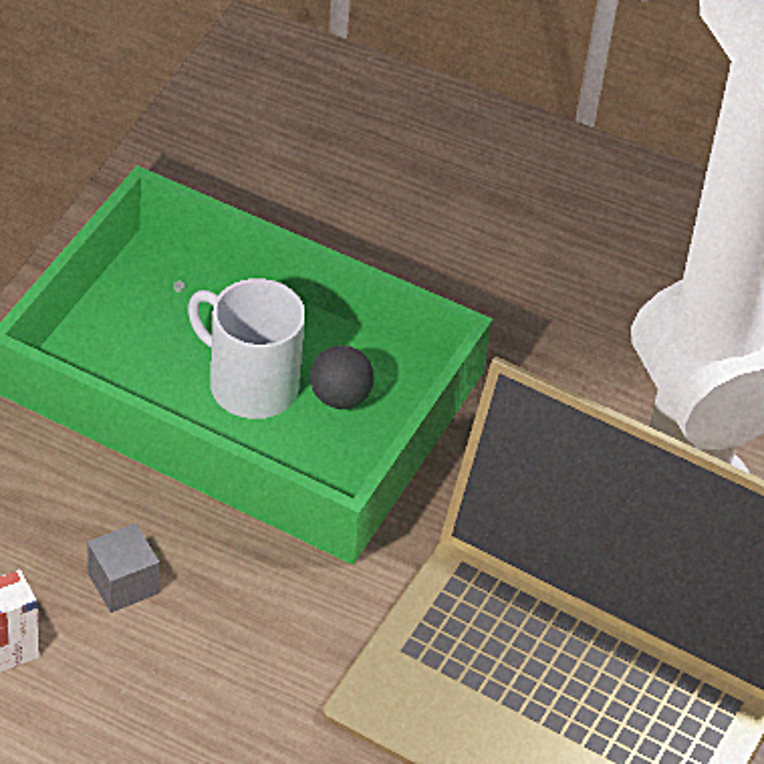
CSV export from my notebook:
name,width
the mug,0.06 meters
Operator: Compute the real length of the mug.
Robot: 0.09 meters
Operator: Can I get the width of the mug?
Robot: 0.06 meters
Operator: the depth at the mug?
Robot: 1.6 meters
